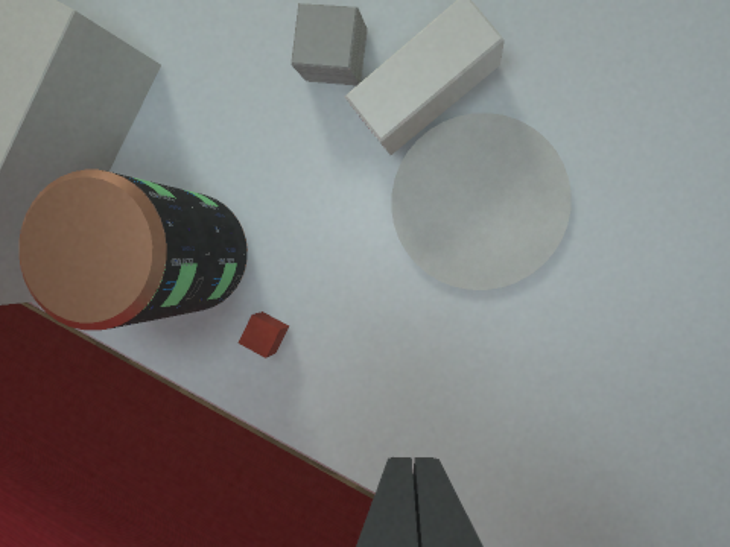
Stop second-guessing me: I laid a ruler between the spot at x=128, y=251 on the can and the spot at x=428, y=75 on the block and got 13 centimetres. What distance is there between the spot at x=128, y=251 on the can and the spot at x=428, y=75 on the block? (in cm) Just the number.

13

